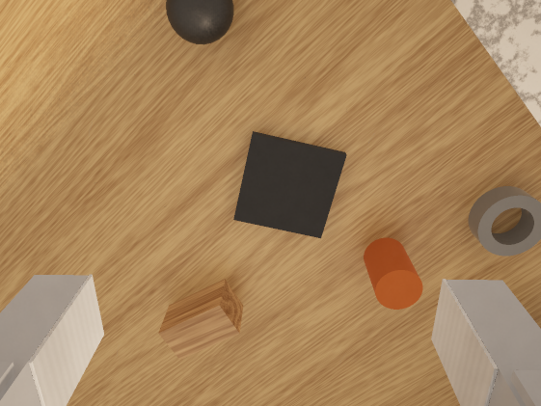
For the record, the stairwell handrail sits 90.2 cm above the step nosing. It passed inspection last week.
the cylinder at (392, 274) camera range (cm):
32.2
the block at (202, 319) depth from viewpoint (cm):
35.6
